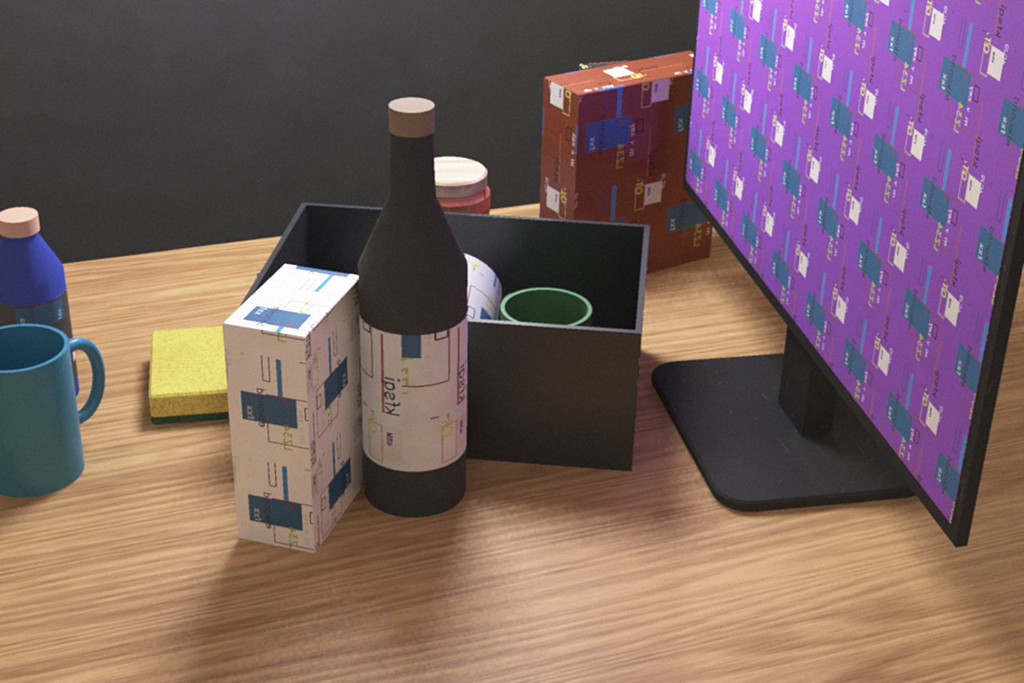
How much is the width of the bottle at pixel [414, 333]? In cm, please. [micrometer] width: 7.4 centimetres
7.4 centimetres wide.
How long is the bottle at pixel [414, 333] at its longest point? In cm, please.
It's 30.5 centimetres long.
